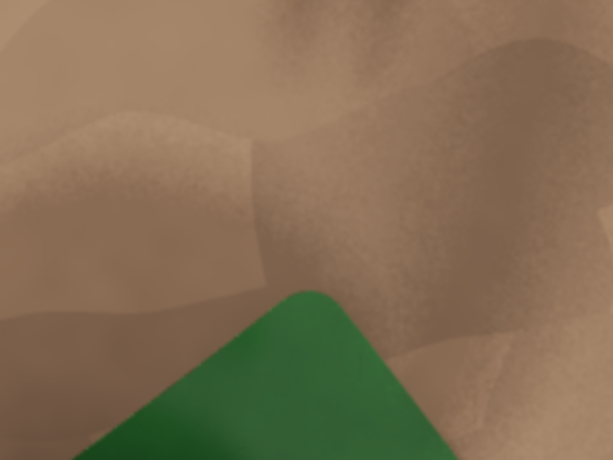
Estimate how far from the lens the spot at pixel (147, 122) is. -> The depth is 14.9 cm.
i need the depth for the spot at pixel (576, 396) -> It's roughly 20.1 cm from the lens.
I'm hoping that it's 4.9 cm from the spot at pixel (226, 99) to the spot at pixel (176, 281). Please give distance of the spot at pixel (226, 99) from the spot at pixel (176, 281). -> Around 5.2 cm.
